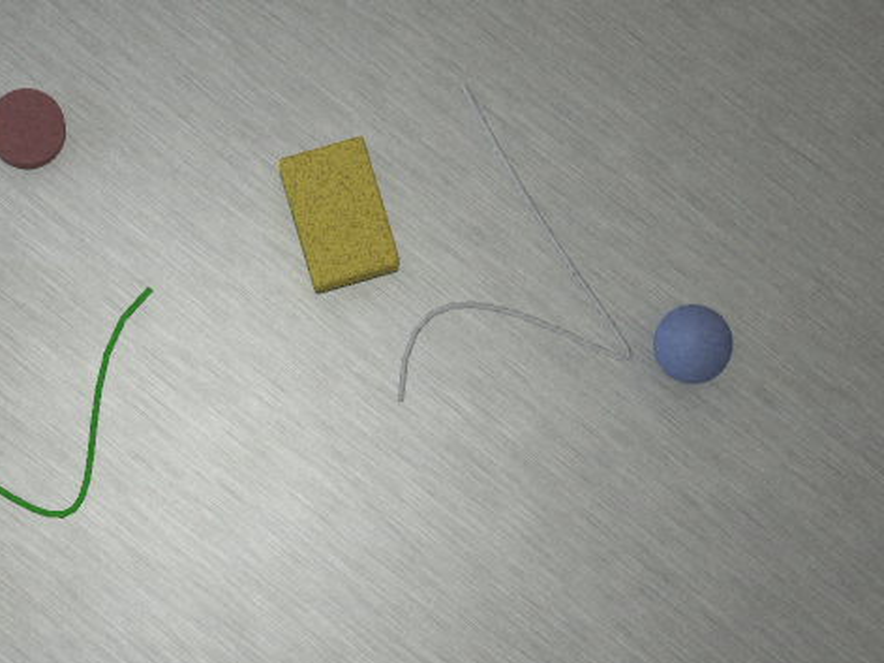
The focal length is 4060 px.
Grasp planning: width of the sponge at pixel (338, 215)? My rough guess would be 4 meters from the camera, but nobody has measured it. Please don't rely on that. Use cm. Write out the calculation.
Depth: about 289.2 cm
Edge pixels: (297, 227), (382, 202)
Size in pixels = sqrt((382 - 297)^2 + (227 - 202)^2) = 89 px
Actual size = depth * size in pixels / focal length = 289.2 * 89 / 4060 = 6.3 cm
